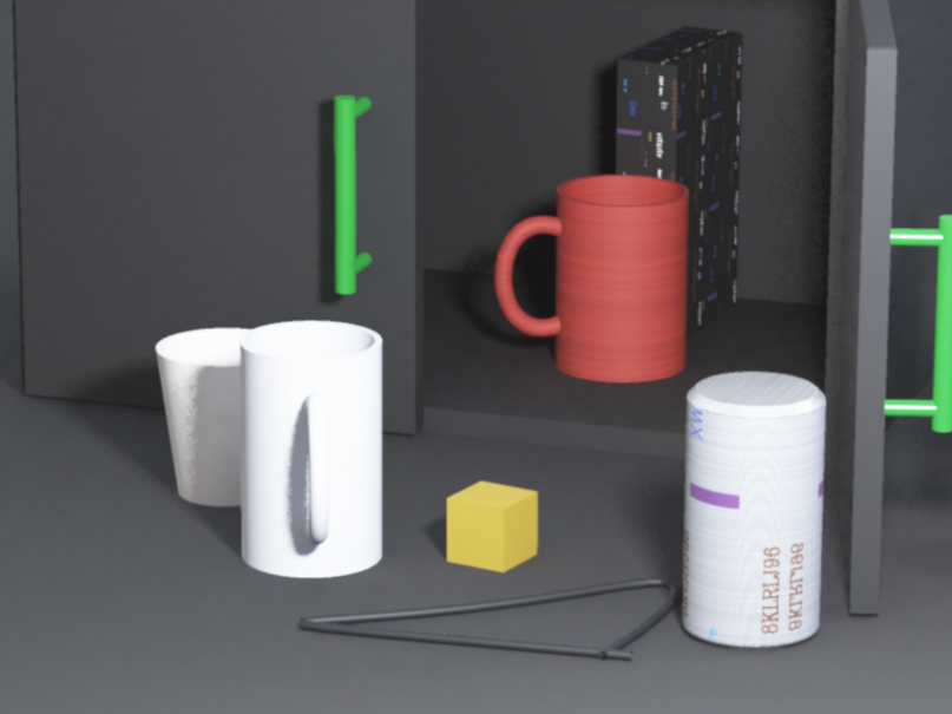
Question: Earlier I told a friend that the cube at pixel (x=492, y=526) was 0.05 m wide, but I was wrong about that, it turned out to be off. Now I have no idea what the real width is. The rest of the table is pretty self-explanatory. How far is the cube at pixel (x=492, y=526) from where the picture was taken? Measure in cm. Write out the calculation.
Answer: Physical span ≈ 4.5 cm
Endpoints: (448, 525), (536, 528)
Apparent span = √((536 − 448)² + (528 − 525)²) = 88 px
Focal length ≈ 4560 px
Distance from the camera = focal length × physical span / apparent span = 4560 × 4.5 / 88 = 233.2 cm
